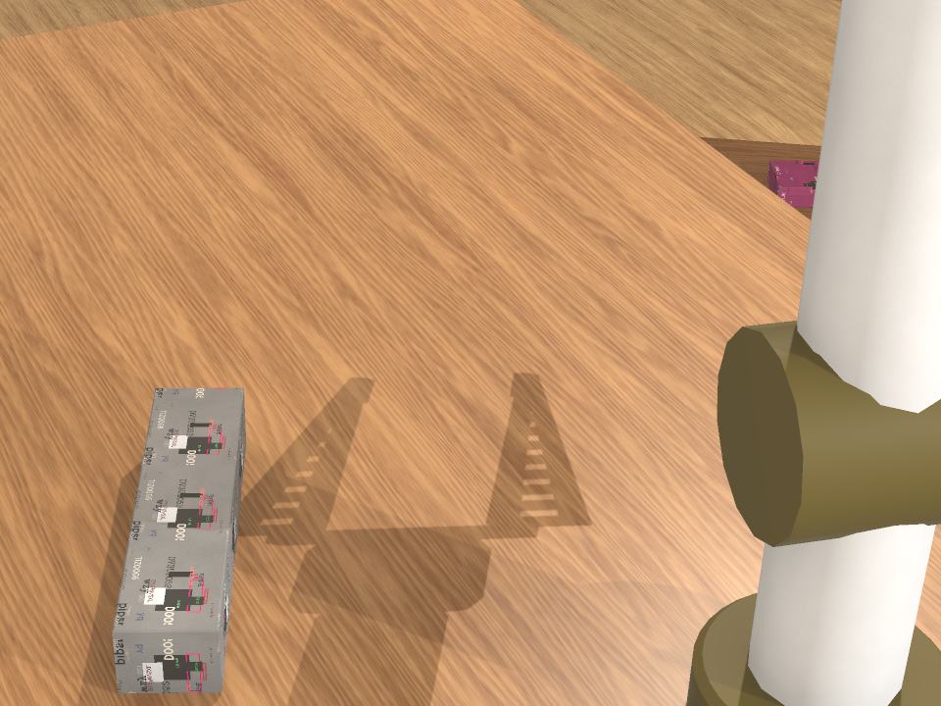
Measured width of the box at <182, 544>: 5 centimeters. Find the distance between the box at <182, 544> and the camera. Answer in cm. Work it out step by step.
Real span = 5.0 cm (your figure)
Edge pixels: (129, 535), (235, 545)
Span in pixels = √((235 - 129)² + (545 - 535)²) = 106 px
Focal length ≈ 1850 px
Distance from the camera = focal length × real span / span in pixels = 1850 × 5.0 / 106 = 87.3 cm
